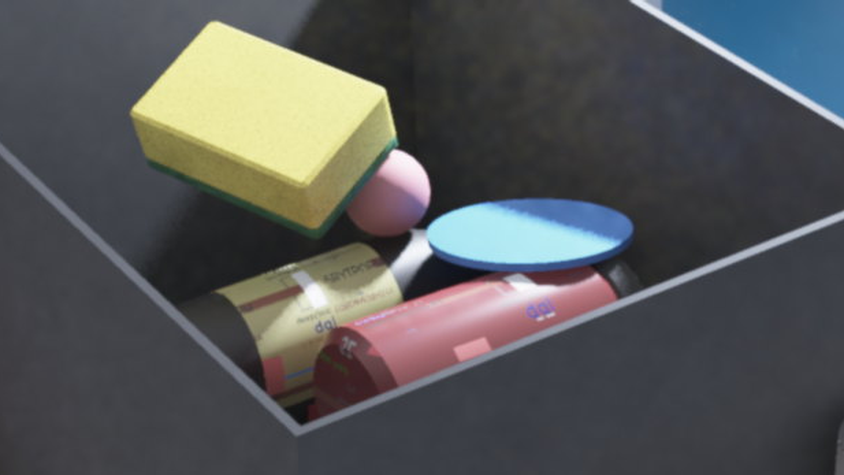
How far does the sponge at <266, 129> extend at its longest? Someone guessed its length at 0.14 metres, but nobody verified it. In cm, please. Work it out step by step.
Distance ≈ 108.9 cm
Endpoints: (158, 80), (372, 174)
Size in the image = √((372 - 158)² + (174 - 80)²) = 234 px
Focal length ≈ 2410 px
Physical size = distance · size in the image / focal length = 108.9 · 234 / 2410 = 10.6 cm
